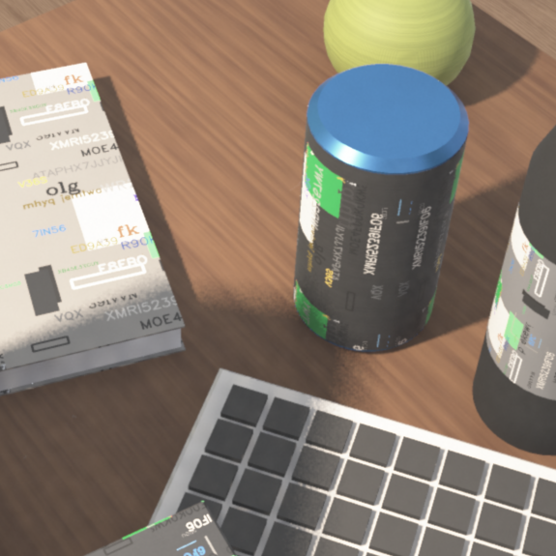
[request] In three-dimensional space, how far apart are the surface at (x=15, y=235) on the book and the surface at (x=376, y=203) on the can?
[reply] 0.189 m
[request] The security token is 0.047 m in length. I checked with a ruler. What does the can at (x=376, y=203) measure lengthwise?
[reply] 0.132 m
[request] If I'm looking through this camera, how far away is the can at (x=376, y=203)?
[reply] 0.503 m
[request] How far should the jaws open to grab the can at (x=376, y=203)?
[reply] 0.063 m
